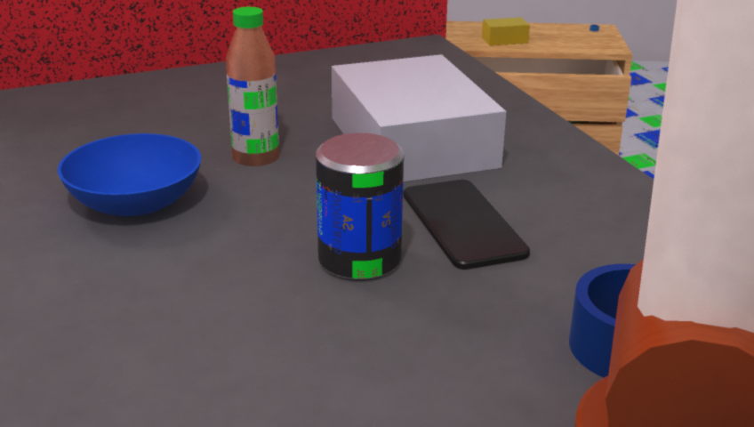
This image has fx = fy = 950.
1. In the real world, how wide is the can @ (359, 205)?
7.1 centimetres
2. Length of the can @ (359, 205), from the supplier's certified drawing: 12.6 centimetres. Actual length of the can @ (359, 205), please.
12.6 centimetres
